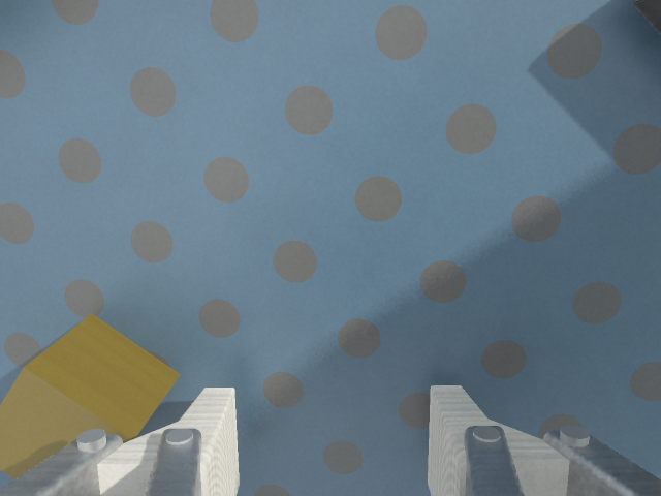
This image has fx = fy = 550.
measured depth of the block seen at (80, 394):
11 centimeters.
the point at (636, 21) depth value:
10 centimeters.
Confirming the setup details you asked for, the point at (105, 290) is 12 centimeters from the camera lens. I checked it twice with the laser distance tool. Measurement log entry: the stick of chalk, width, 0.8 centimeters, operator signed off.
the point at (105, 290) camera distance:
12 centimeters.
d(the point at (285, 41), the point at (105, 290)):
7 centimeters.
